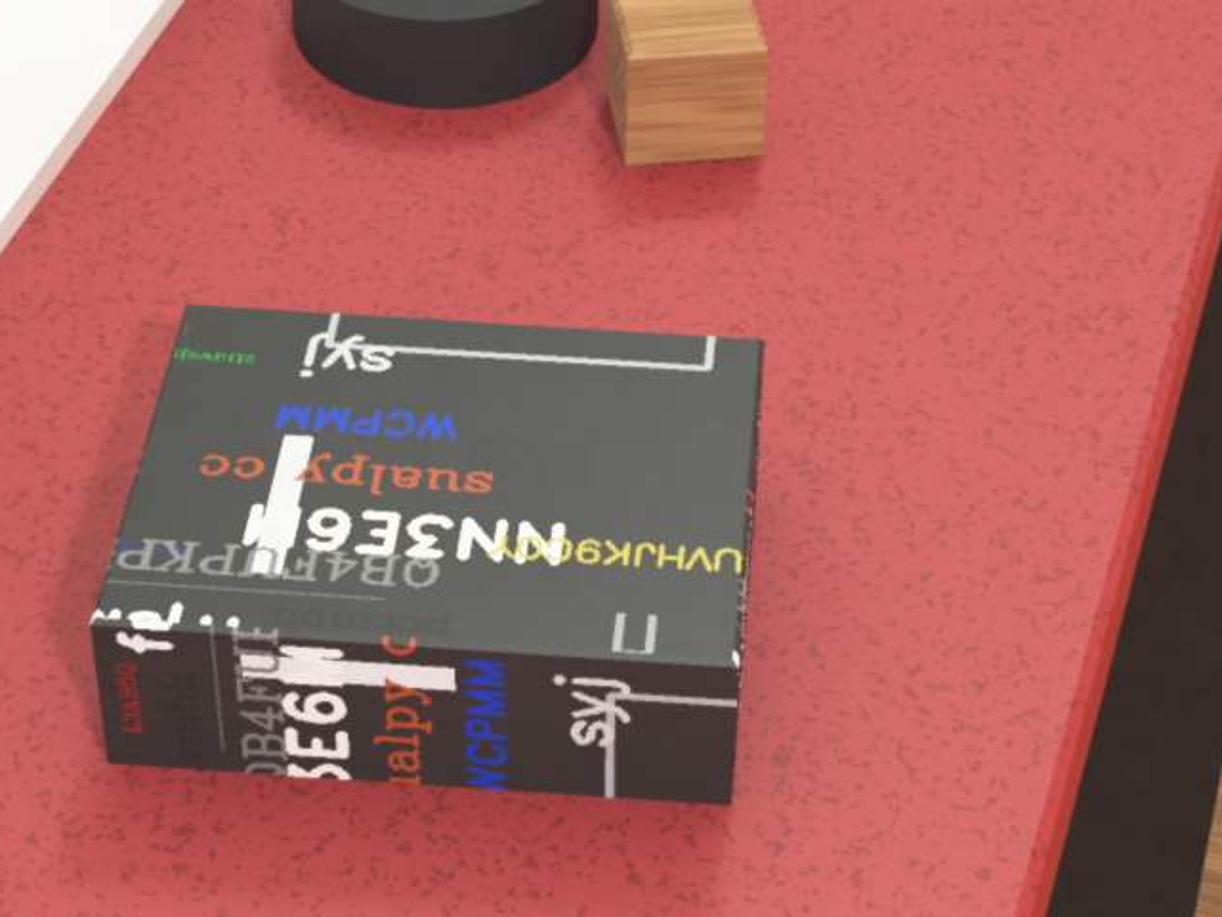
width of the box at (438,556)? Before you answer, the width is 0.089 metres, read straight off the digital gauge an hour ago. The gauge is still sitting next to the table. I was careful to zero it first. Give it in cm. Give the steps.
Physical span ≈ 8.9 cm, as given
No estimate is needed, so the answer is 8.9 cm.
